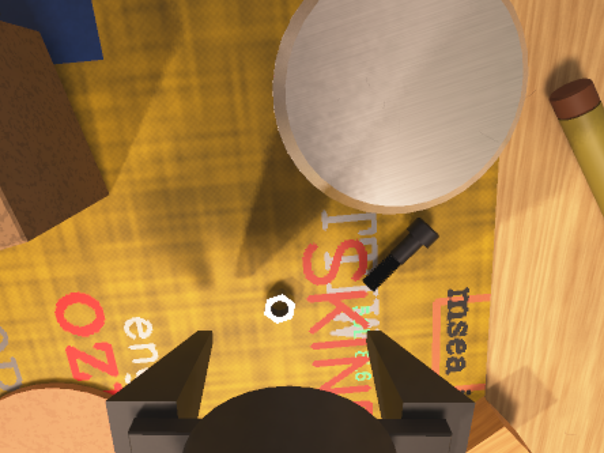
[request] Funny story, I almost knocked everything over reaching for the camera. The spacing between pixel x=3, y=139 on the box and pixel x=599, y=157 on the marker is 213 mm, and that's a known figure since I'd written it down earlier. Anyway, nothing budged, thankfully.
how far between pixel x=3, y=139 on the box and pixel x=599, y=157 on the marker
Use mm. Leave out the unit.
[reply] 213
